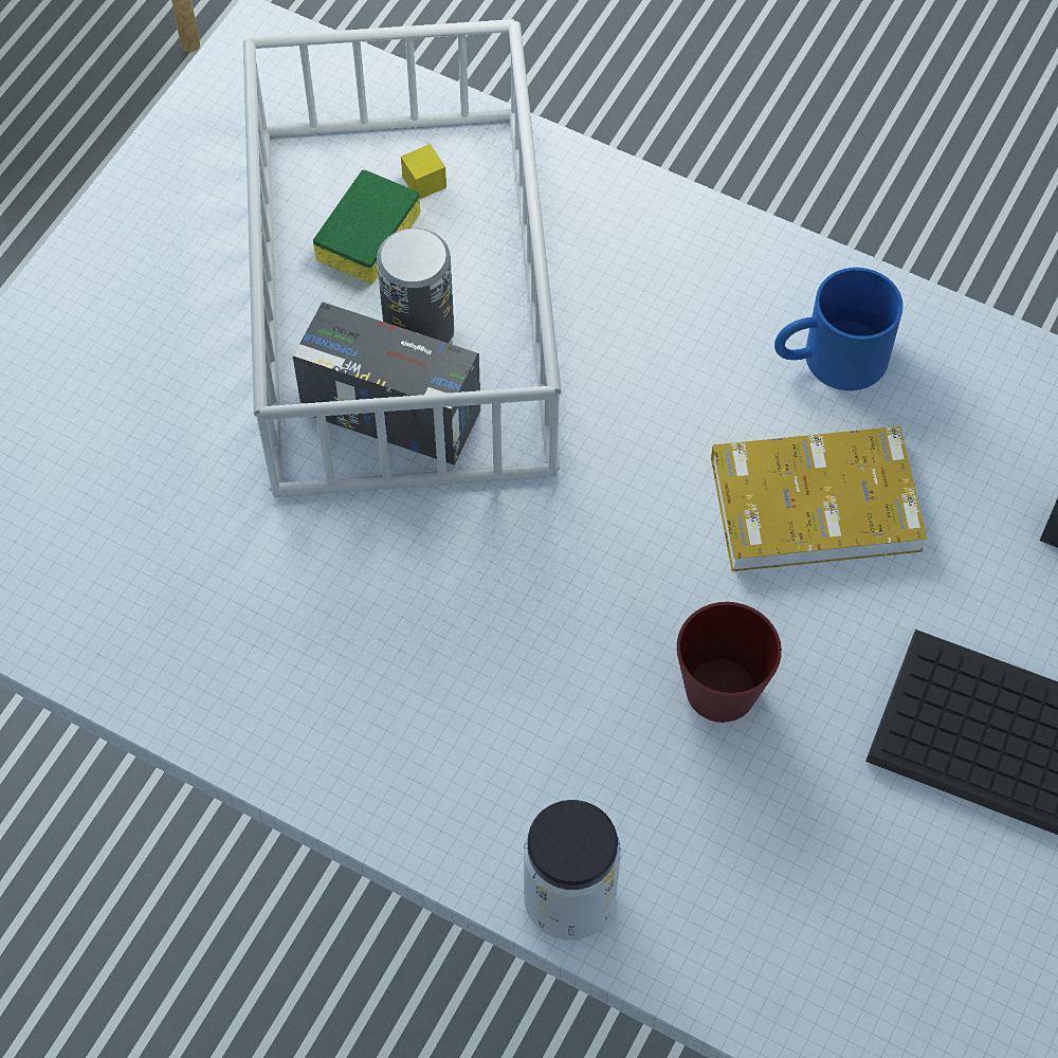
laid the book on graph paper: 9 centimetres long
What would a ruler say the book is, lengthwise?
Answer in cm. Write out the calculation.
Physical size ≈ 9.0 cm (as stated)
There's nothing to calculate: the length is 9.0 cm.
